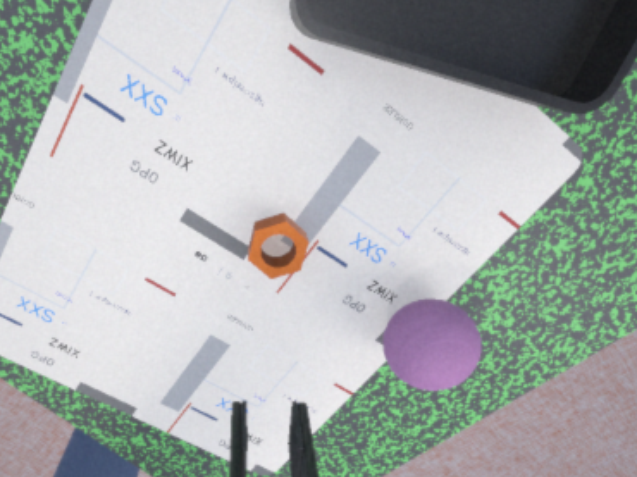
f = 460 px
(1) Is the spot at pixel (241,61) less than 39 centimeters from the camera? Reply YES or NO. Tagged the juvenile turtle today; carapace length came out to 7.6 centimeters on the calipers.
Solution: YES
